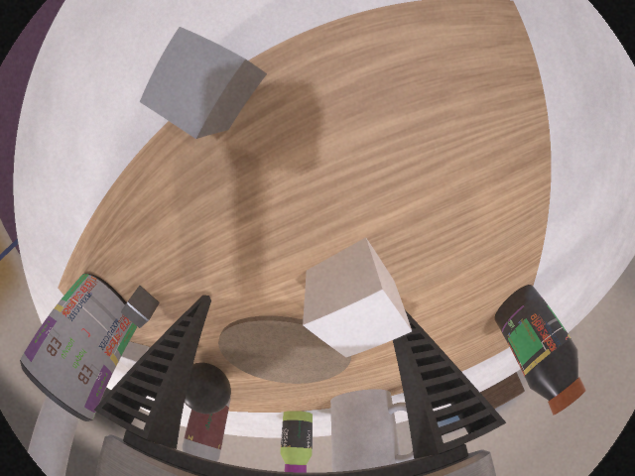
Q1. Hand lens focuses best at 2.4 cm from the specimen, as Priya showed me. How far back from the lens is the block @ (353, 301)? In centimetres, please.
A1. 7.7 cm.

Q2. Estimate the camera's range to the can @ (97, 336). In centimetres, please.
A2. 9.5 cm.

